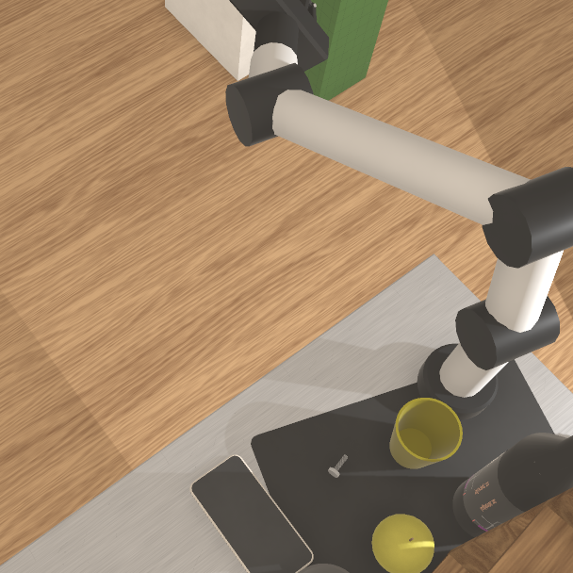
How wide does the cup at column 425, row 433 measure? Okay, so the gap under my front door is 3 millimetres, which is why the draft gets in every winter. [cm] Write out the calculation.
Depth ≈ 92.4 cm
Edges: (390, 442), (459, 419)
Apparent size = sqrt((459 - 390)^2 + (442 - 419)^2) = 73 px
Focal length ≈ 800 px
Physical size = depth * apparent size / focal length = 92.4 * 73 / 800 = 8.4 cm
